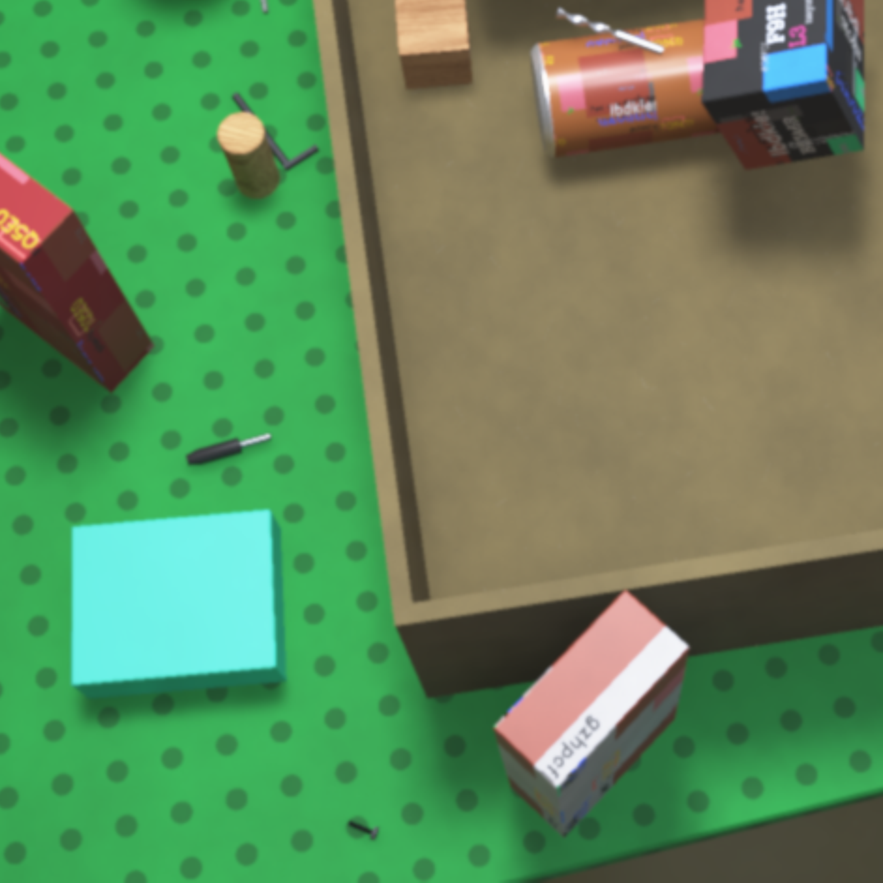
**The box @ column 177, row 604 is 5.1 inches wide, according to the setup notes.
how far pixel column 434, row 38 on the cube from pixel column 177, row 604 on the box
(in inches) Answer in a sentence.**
It comes to 16.5 inches.

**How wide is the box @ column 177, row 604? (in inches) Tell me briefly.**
5.1 inches

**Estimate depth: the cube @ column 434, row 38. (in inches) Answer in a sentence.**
It's 50.5 inches away.

